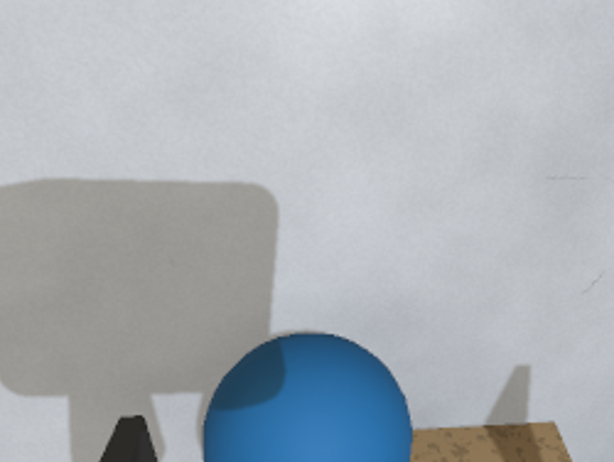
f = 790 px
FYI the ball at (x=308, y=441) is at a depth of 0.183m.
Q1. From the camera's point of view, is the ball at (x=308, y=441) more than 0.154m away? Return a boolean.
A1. true

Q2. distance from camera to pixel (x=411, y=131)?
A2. about 0.194m

